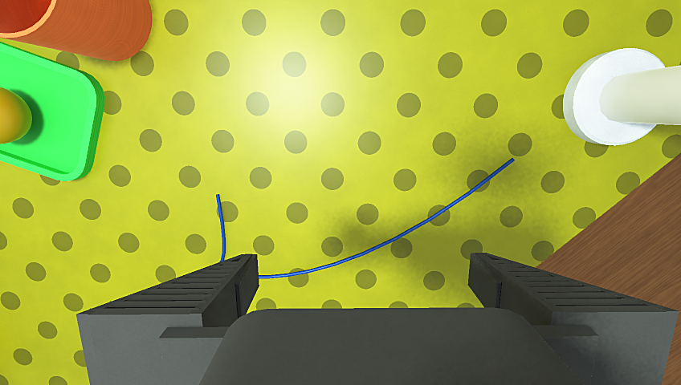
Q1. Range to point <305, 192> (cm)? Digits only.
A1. 38.1

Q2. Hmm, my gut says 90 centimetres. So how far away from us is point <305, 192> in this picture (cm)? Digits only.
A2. 38.1

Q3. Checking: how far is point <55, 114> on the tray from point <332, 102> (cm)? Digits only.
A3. 29.3

